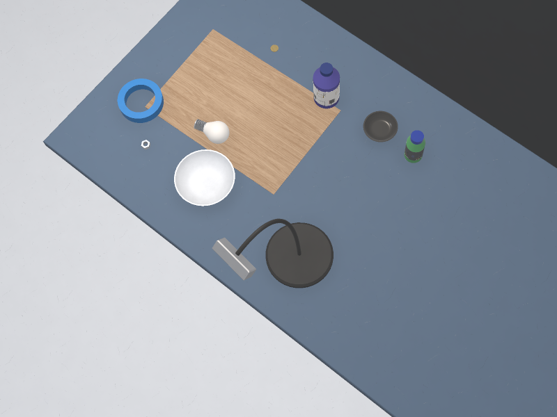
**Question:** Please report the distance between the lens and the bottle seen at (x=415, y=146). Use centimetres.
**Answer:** Roughly 206 cm.

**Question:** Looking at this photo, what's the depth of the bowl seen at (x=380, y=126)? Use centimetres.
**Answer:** Estimated at 217 cm.

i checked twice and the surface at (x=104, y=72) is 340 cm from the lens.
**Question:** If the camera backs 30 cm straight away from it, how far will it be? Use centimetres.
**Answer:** That comes to 370 cm.

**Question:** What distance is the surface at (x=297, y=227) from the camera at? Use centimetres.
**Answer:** It's 227 cm away.

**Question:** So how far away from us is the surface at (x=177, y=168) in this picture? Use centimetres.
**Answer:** That's 232 cm.

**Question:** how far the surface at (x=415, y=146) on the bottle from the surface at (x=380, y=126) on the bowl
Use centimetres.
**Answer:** It comes to 15 cm.

